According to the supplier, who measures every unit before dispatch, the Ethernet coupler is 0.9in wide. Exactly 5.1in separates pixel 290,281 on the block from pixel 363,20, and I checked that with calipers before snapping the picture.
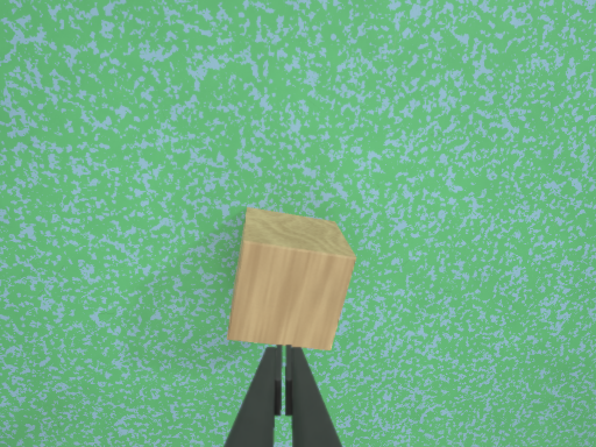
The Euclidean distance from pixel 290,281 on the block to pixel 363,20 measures 5.1in.
